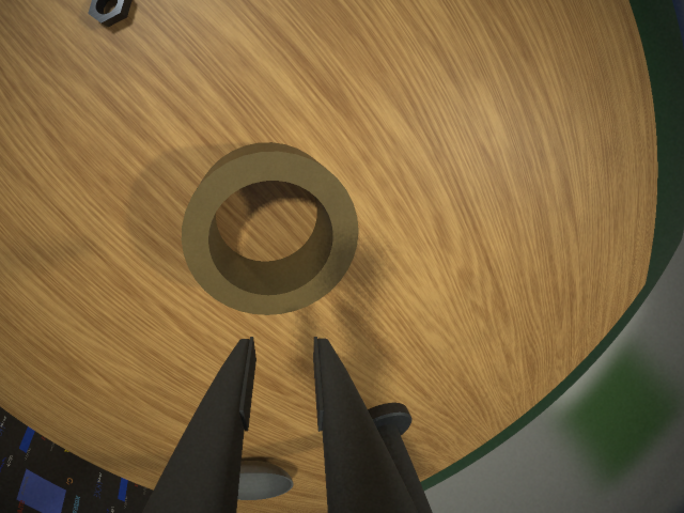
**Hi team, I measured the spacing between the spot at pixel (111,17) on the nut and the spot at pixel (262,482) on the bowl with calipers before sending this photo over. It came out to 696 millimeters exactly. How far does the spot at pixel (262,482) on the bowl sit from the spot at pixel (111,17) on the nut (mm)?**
696 millimeters

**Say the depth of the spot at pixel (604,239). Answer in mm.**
440 millimeters

